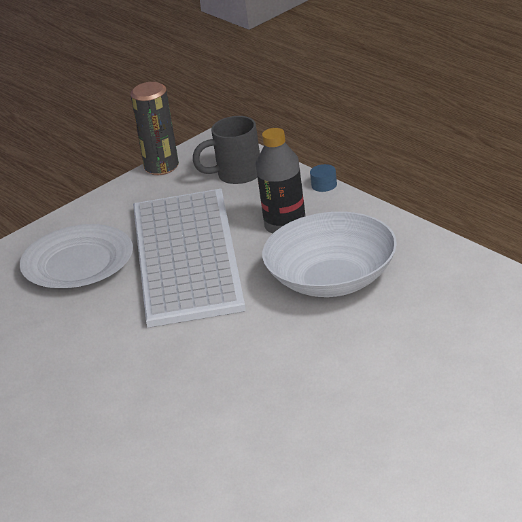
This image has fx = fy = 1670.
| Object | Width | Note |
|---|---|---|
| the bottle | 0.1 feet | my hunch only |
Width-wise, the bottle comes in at 0.2 feet.
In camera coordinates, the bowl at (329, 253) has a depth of 7.4 feet.
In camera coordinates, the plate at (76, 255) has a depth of 7.7 feet.
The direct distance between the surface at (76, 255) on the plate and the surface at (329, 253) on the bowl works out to 1.2 feet.
